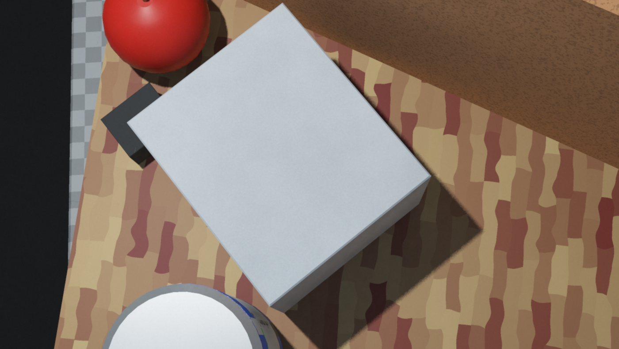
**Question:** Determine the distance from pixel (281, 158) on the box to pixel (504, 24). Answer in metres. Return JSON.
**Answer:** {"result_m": 0.123}

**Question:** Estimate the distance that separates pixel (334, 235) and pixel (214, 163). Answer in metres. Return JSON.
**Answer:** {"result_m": 0.069}

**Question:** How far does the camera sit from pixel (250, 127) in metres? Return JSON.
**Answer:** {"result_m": 0.409}

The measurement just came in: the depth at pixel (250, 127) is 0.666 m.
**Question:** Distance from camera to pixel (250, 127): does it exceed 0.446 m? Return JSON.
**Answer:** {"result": true}

